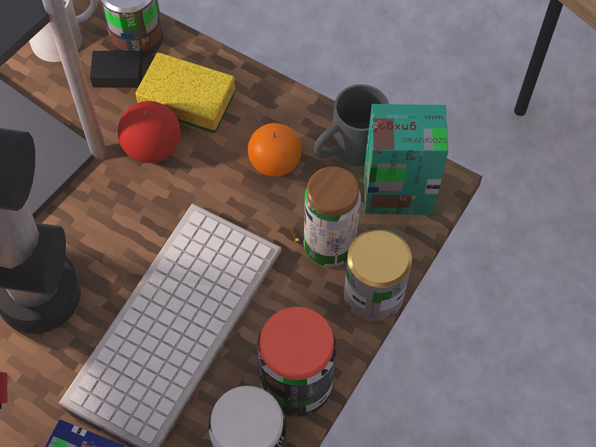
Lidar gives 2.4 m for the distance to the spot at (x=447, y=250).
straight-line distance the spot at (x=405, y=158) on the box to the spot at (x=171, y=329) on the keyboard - 0.34 m.
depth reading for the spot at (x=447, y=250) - 2.4 m.
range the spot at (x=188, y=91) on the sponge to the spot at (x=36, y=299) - 0.35 m.
